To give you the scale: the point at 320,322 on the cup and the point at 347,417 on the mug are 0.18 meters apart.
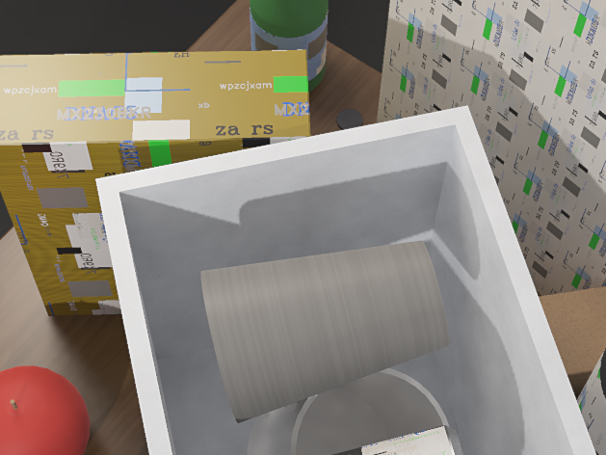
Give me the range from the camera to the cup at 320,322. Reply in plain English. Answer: The z-distance from the camera to the cup at 320,322 is 0.663 meters.
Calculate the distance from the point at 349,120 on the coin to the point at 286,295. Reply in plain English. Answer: A straight line from the point at 349,120 on the coin to the point at 286,295 would be 0.37 meters long.
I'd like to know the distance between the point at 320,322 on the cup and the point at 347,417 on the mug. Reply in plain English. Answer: As the crow flies, the point at 320,322 on the cup to the point at 347,417 on the mug is 0.18 meters.
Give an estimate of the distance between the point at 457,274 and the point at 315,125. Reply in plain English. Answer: From the point at 457,274 to the point at 315,125 it is 0.256 meters.
